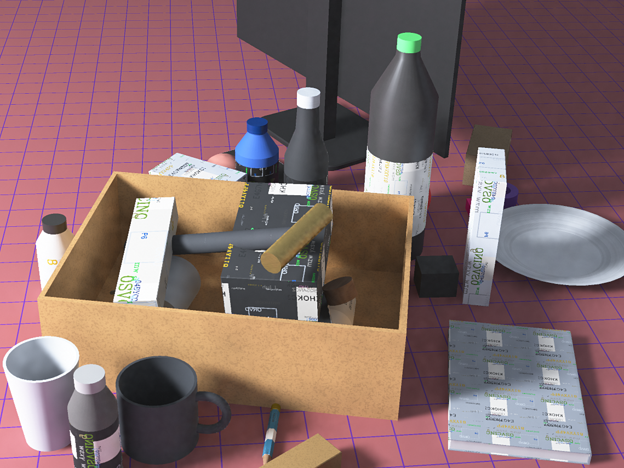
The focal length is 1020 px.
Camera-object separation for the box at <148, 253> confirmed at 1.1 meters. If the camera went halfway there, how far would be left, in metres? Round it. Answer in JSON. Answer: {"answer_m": 0.55}
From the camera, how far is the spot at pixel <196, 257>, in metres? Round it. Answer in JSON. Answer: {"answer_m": 1.28}
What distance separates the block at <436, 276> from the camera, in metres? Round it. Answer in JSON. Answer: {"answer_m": 1.21}
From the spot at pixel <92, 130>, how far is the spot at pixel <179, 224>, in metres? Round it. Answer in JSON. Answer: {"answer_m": 0.39}
